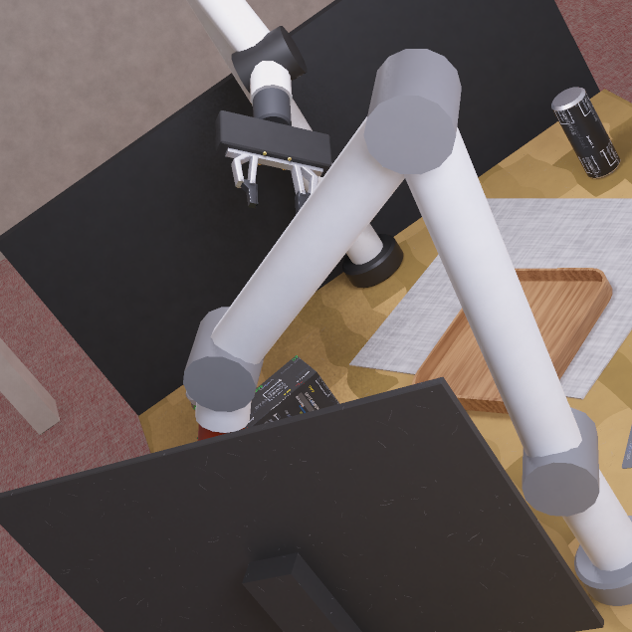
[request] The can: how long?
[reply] It's about 0.14 meters long.
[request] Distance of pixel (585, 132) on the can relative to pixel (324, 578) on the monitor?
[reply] Straight line: 0.93 meters.
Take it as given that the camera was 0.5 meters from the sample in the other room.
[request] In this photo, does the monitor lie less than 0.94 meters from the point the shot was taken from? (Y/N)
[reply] N
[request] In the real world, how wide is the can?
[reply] It's about 0.05 meters across.
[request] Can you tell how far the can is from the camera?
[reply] The camera is 1.93 meters from the can.
